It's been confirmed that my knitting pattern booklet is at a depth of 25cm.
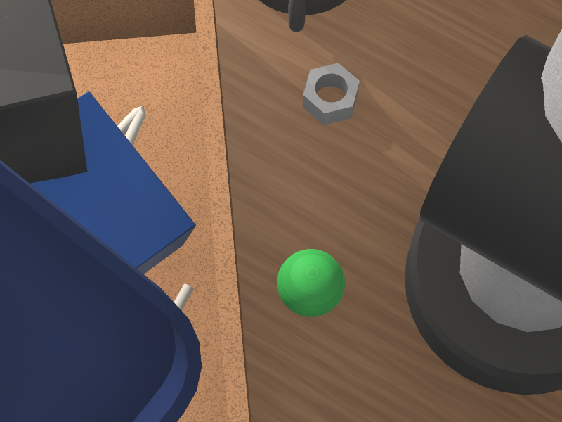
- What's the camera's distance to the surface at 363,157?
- 75.9cm.
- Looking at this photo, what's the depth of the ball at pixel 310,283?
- 68.6cm.
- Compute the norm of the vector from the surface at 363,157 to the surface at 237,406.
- 31.1cm.
